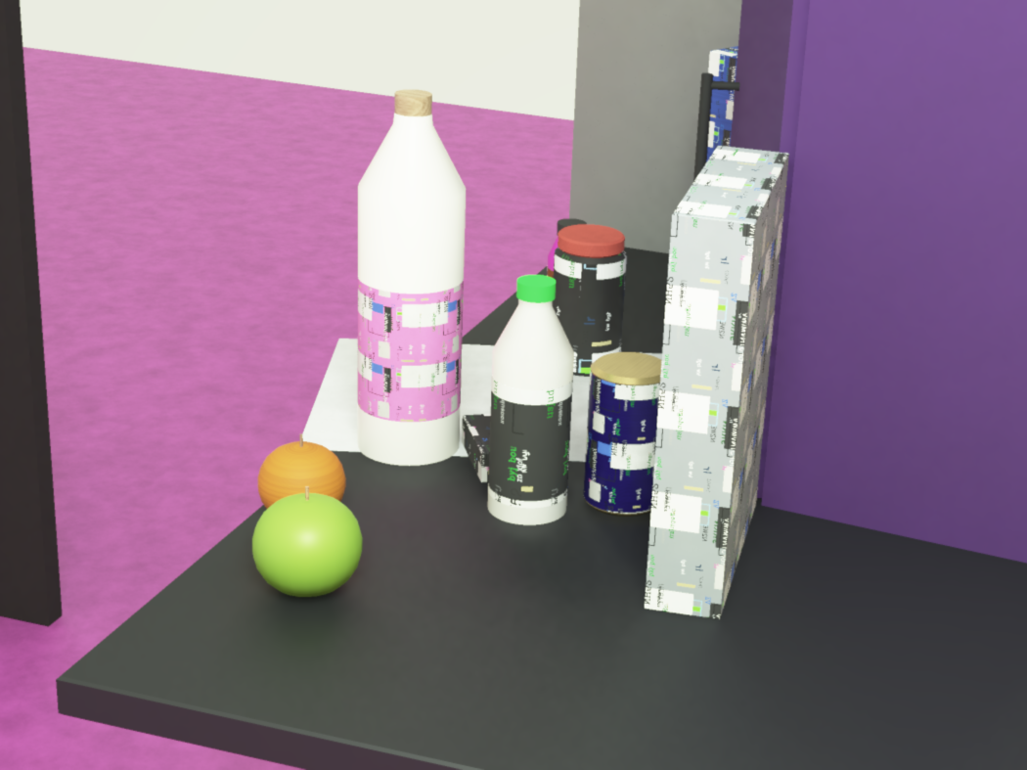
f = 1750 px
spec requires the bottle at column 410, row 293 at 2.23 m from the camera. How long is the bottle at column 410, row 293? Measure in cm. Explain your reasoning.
Distance from the camera ≈ 144.7 cm
Edge pixels: (411, 89), (411, 465)
Span in the image = 465 − 89 = 376 px
True span = distance from the camera × span in the image / focal length = 144.7 × 376 / 1750 = 31.1 cm
